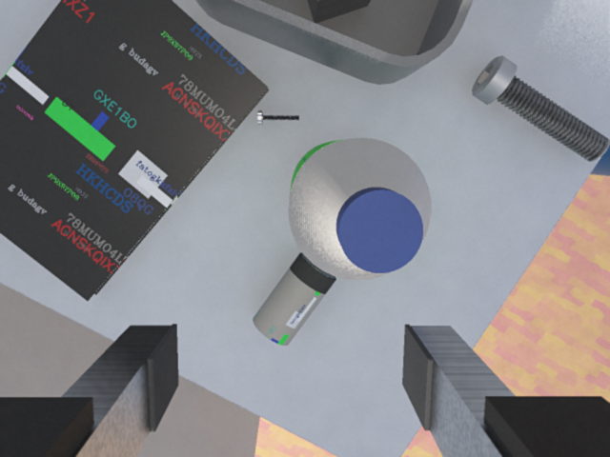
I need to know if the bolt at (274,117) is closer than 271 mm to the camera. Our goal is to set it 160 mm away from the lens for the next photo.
no
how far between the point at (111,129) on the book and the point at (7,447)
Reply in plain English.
The distance is about 293 mm.
